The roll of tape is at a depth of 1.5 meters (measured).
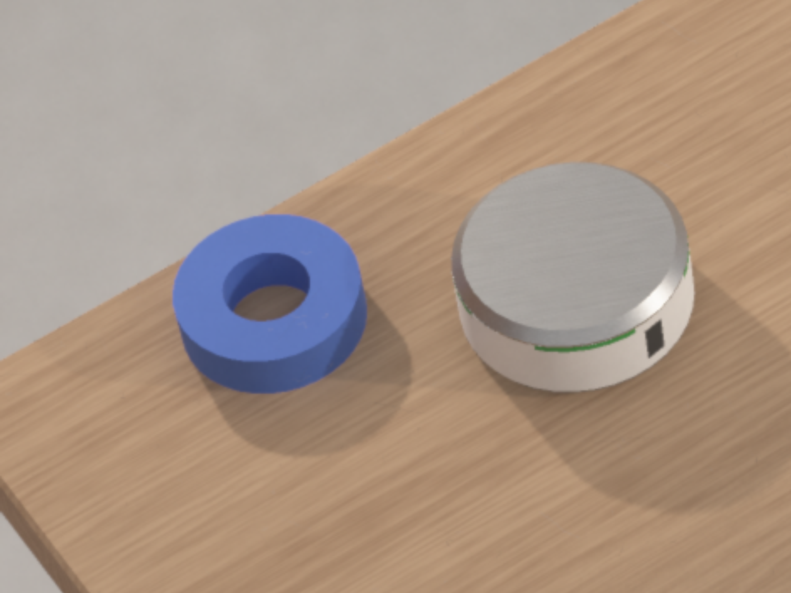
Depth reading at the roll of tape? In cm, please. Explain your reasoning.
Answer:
Distance from the camera ≈ 150.0 cm, as given
There's nothing to calculate: the depth is 150.0 cm.
